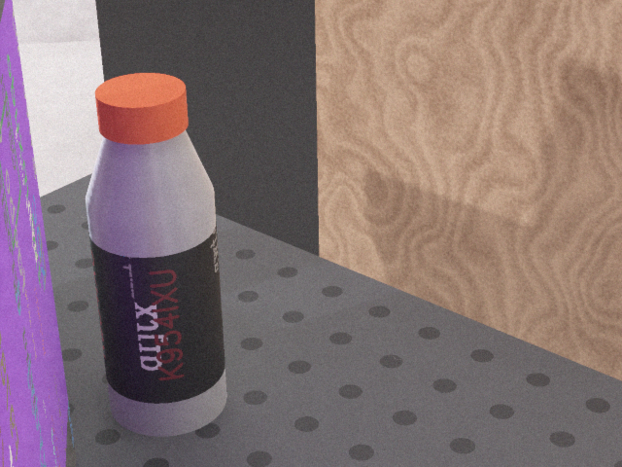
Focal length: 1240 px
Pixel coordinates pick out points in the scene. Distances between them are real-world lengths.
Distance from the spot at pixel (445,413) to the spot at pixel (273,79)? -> The 3D distance between the spot at pixel (273,79) and the spot at pixel (445,413) comes to 114 centimetres.
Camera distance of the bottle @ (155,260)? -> The z-distance from the camera to the bottle @ (155,260) is 41.7 centimetres.
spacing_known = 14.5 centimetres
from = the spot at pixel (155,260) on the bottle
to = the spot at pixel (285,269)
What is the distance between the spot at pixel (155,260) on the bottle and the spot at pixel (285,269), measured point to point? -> The Euclidean distance from the spot at pixel (155,260) on the bottle to the spot at pixel (285,269) measures 14.5 centimetres.
